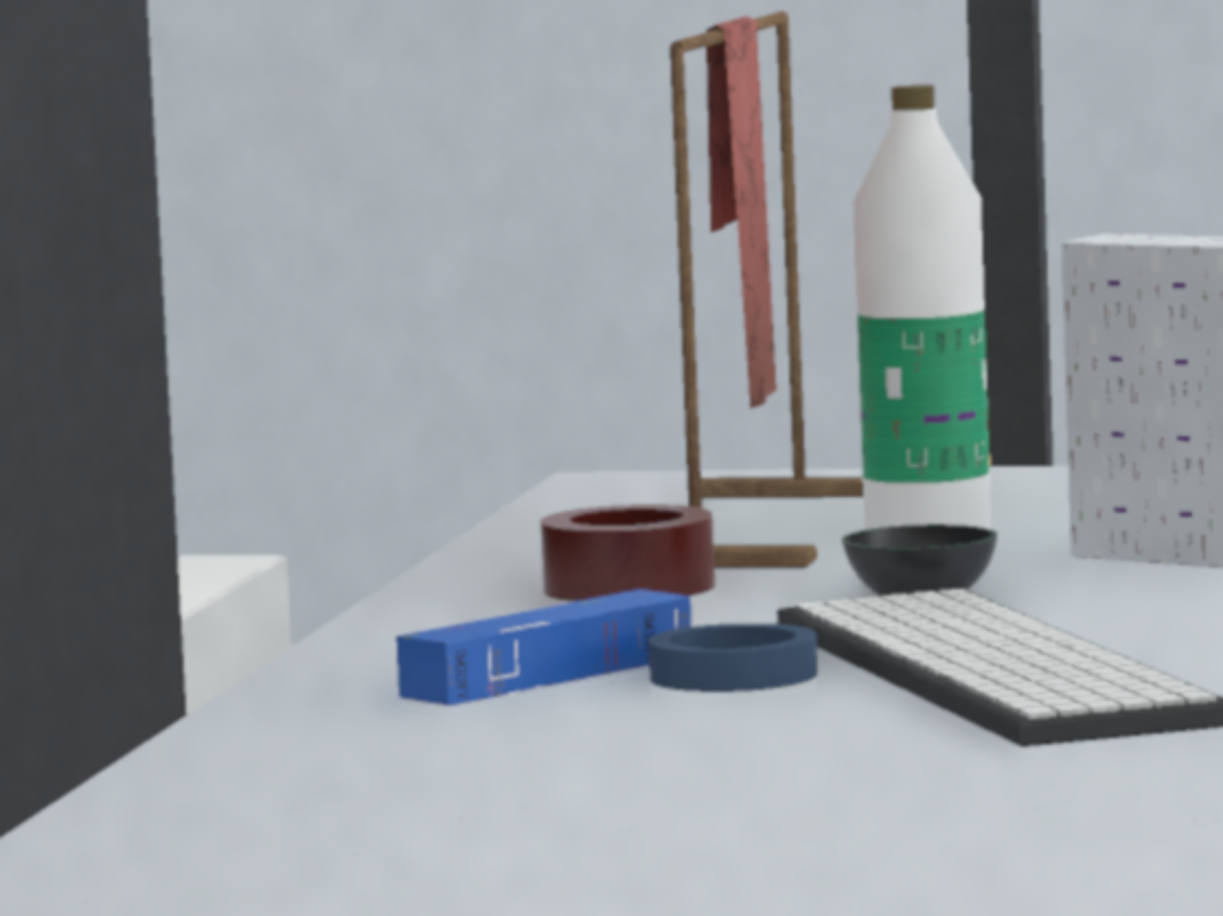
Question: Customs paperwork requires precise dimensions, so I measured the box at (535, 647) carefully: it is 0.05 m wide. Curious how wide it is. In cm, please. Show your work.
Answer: Actual span = 5.0 cm (given)
There's nothing to calculate: the width is 5.0 cm.
